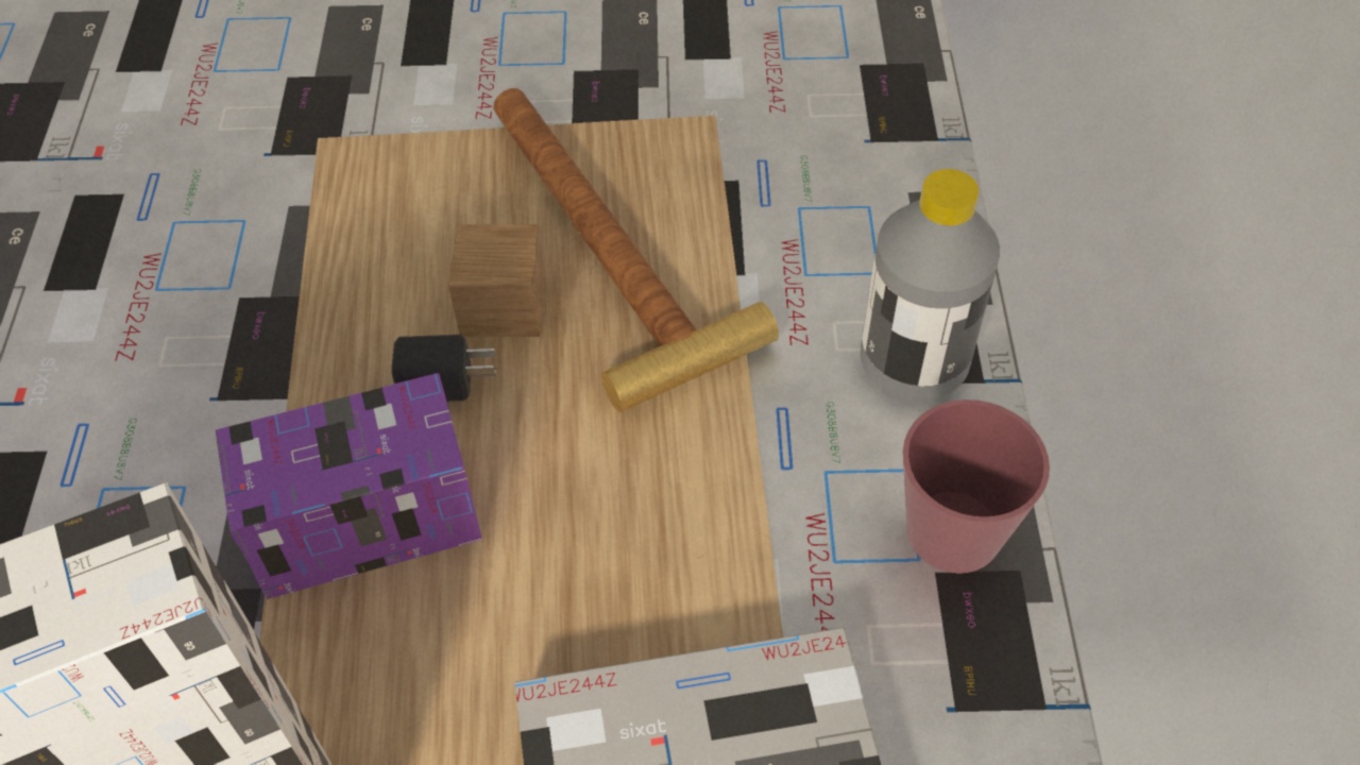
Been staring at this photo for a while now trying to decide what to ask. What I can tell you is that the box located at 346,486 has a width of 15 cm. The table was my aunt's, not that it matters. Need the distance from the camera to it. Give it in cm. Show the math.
True size = 15.0 cm (your figure)
Edges: (227, 517), (461, 458)
Apparent size = √((461 − 227)² + (517 − 458)²) = 241 px
Focal length ≈ 1370 px
Depth = focal length × true size / apparent size = 1370 × 15.0 / 241 = 85.3 cm
